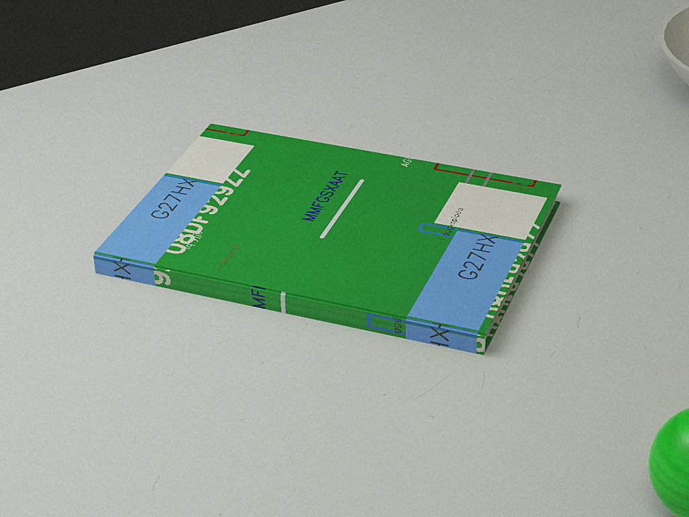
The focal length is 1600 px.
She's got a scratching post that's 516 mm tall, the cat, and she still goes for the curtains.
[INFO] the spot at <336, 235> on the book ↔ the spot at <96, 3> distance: 1818 mm
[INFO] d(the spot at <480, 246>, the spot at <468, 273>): 21 mm
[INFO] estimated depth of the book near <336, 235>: 704 mm
